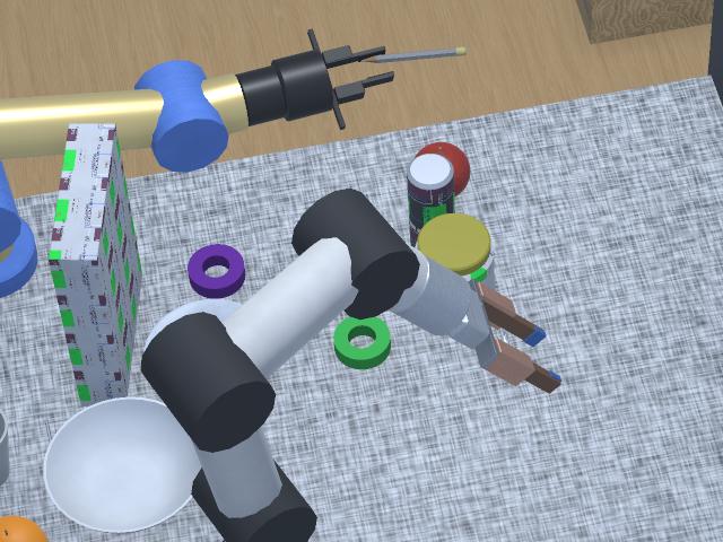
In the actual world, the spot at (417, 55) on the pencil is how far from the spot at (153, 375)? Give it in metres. 0.72 metres
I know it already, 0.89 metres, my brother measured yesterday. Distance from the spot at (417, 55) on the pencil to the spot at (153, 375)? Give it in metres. 0.89 metres
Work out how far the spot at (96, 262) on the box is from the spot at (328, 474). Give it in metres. 0.45 metres
